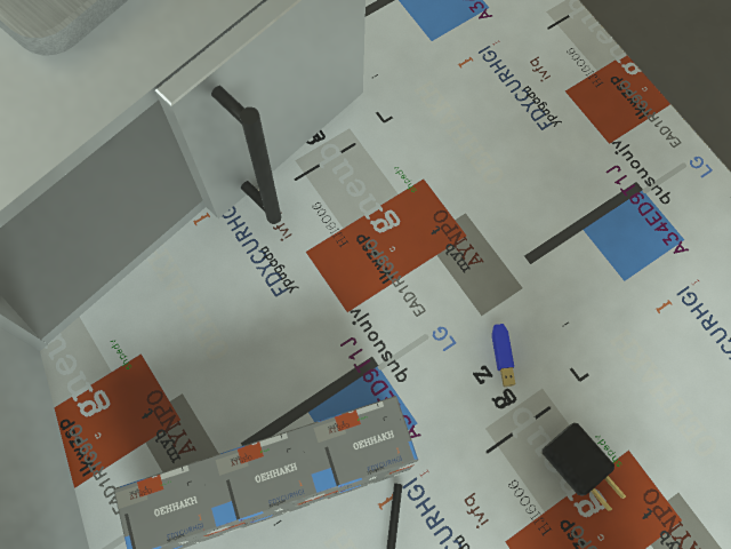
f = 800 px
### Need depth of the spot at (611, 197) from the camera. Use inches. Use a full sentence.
The range from the camera to the spot at (611, 197) is 24 inches.

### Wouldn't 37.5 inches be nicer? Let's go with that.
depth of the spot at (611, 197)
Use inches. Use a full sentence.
Relative to the camera, the spot at (611, 197) sits at a depth of 24 inches.

